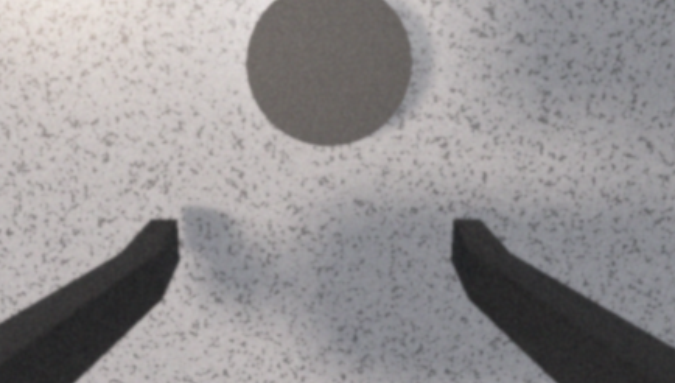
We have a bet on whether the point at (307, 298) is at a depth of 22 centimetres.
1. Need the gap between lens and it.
About 18.7 centimetres.
